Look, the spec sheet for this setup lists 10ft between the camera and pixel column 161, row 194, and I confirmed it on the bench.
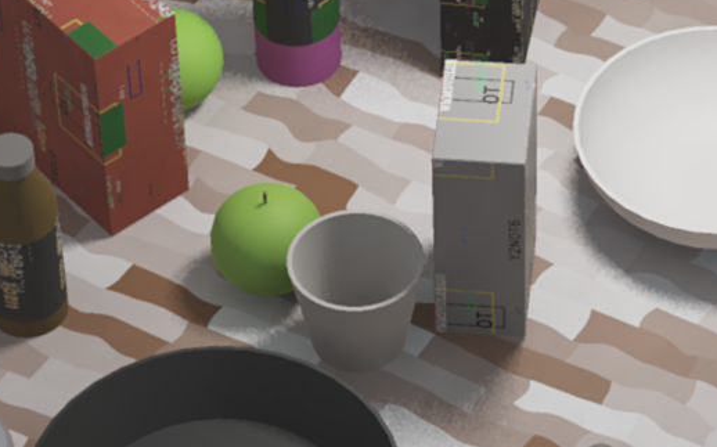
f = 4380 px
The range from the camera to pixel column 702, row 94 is 10ft.
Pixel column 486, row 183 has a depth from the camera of 9ft.
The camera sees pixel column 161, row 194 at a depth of 10ft.
